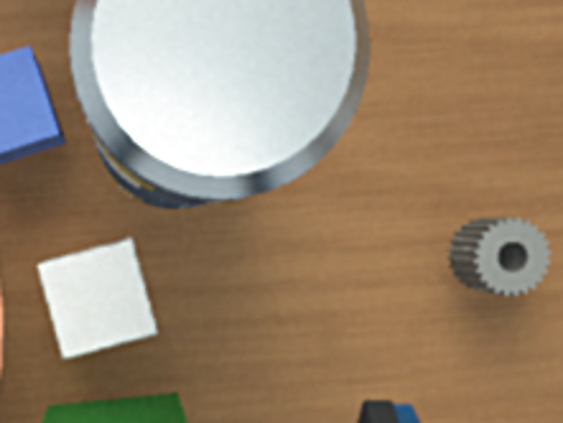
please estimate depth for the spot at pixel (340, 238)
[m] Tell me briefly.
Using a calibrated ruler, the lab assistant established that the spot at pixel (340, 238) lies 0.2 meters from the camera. No need to estimate: it's 0.2 meters.
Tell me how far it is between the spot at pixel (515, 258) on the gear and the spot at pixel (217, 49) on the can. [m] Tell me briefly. Straight line: 0.131 meters.
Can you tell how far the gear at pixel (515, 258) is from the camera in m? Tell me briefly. That's 0.2 meters.
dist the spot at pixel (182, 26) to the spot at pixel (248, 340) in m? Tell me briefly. Straight line: 0.118 meters.
